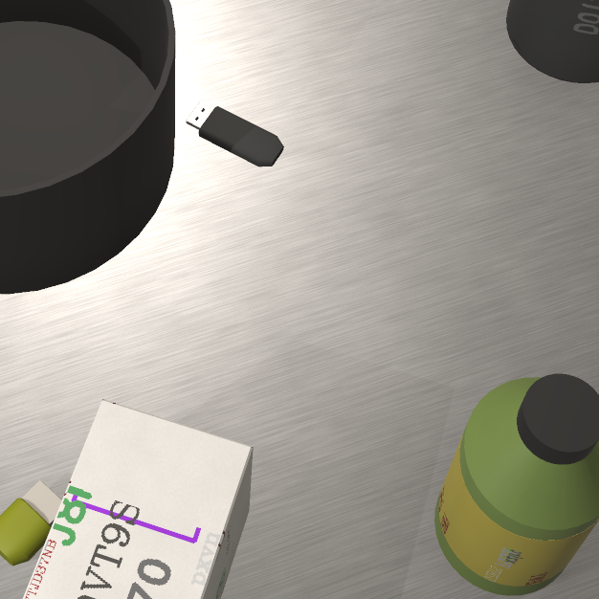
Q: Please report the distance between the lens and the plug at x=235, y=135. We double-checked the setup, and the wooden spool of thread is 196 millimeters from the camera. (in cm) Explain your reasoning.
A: Actual span ~ 5.1 cm
Opposite edges: (192, 112), (278, 156)
Span in the image = sqrt((278 - 192)**2 + (156 - 112)**2) = 97 px
Focal length ~ 1430 px
Distance from the camera = focal length * actual span / span in the image = 1430 * 5.1 / 97 = 75.2 cm
